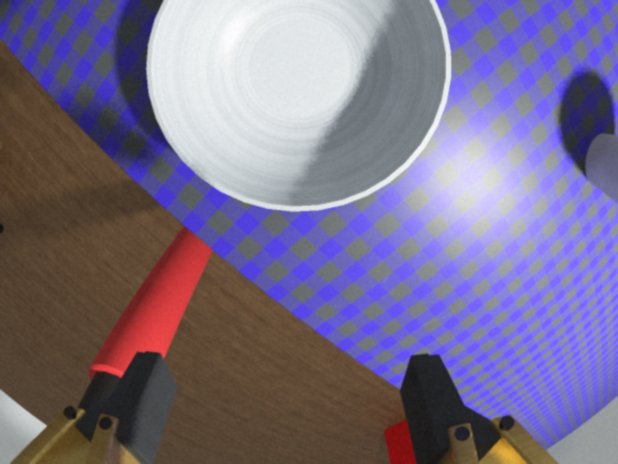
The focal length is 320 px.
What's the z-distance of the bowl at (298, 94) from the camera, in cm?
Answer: Approx. 20.3cm.
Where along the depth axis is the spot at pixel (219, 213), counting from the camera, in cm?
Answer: Approx. 24.5cm.
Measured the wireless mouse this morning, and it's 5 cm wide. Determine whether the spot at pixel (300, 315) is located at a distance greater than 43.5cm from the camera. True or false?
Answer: False.
